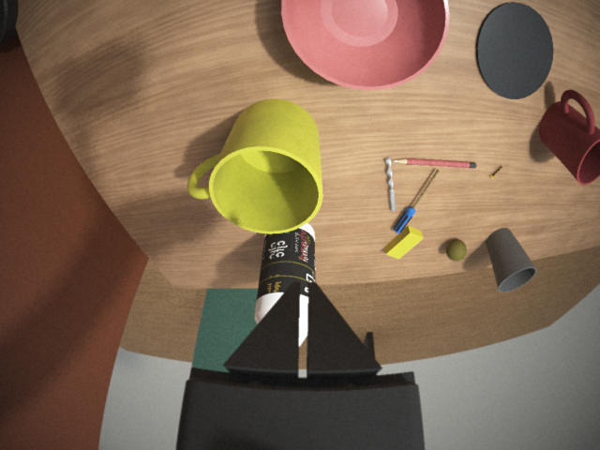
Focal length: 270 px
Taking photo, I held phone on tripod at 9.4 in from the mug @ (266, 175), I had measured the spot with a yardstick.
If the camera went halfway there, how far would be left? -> 4.7 in
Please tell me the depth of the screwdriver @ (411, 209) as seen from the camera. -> 10.5 in
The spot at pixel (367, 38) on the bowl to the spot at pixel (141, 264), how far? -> 20.6 in
